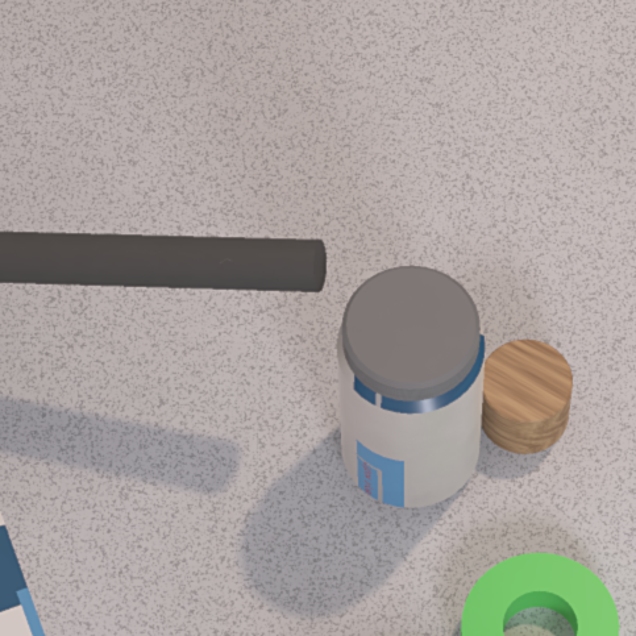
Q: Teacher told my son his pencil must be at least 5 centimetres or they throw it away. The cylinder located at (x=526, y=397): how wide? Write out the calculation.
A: Distance ≈ 126.0 cm
Opposite edges: (484, 394), (570, 399)
Apparent size = √((570 − 484)² + (399 − 394)²) = 86 px
Focal length ≈ 2900 px
Physical size = distance × apparent size / focal length = 126.0 × 86 / 2900 = 3.7 cm
